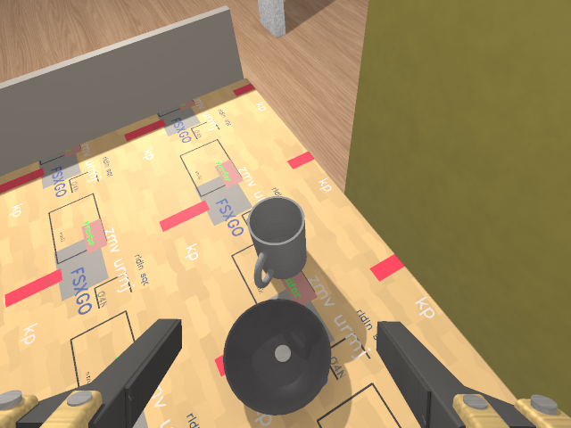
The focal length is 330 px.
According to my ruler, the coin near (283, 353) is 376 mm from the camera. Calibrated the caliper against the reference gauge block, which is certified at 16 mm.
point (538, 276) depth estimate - 629 mm
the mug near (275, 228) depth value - 440 mm
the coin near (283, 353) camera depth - 376 mm
